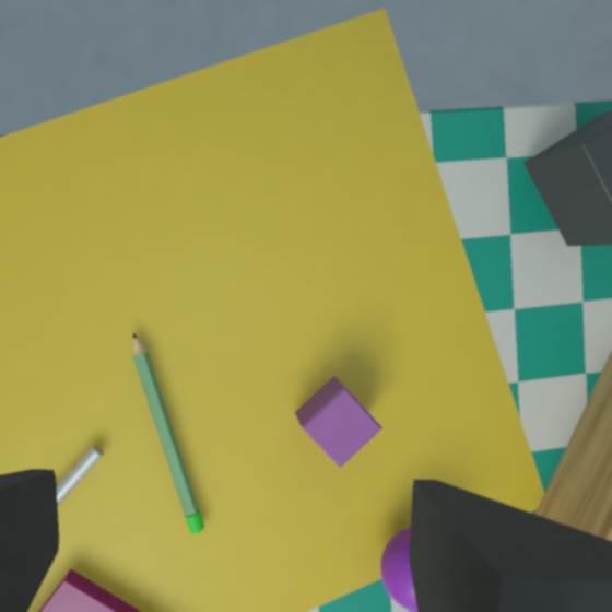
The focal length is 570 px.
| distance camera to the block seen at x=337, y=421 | 0.29 m |
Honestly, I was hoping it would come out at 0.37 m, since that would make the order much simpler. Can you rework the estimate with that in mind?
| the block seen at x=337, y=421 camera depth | 0.29 m |
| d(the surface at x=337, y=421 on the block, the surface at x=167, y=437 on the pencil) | 0.09 m |
